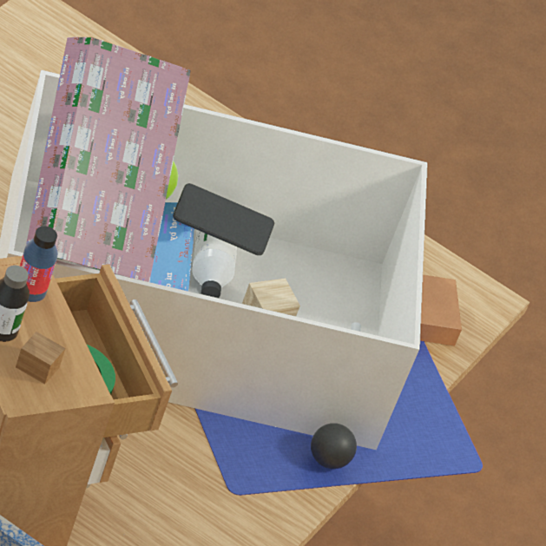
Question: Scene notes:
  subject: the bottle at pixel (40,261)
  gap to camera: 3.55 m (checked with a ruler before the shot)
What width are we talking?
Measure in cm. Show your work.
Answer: Distance from the camera ~ 355.0 cm (given)
Endpoints: (22, 259), (53, 268)
Size in the image = sqrt((53 - 22)**2 + (268 - 259)**2) = 32 px
Focal length ~ 3120 px
True size = distance from the camera * size in the image / focal length = 355.0 * 32 / 3120 = 3.6 cm
